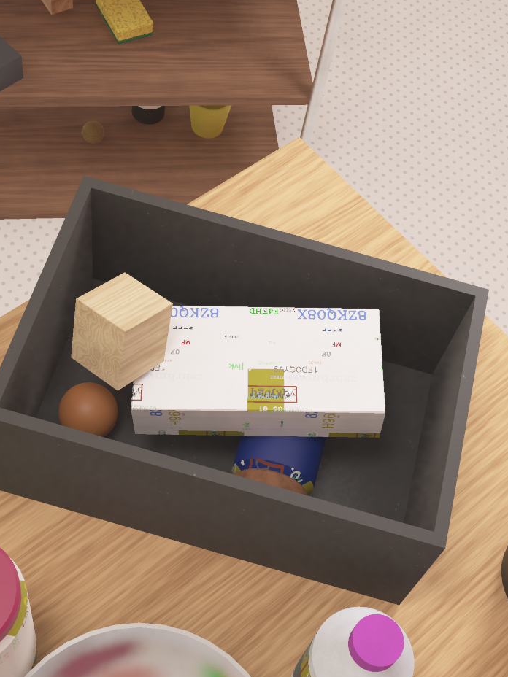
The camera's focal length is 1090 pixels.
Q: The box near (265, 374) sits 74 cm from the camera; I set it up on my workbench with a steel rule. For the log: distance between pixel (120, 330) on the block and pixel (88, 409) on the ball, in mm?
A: 108
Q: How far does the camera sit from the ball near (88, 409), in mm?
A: 770
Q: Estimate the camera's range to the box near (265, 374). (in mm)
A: 740
